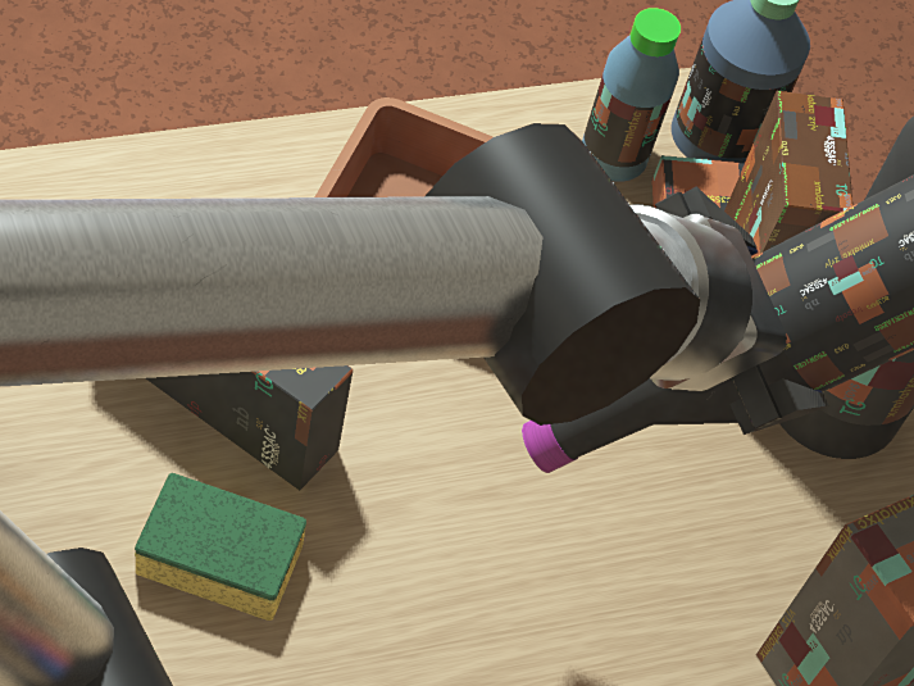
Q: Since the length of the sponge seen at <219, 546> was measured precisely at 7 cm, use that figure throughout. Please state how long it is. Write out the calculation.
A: Physical span = 7.0 cm, as given
No estimate is needed, so the answer is 7.0 cm.
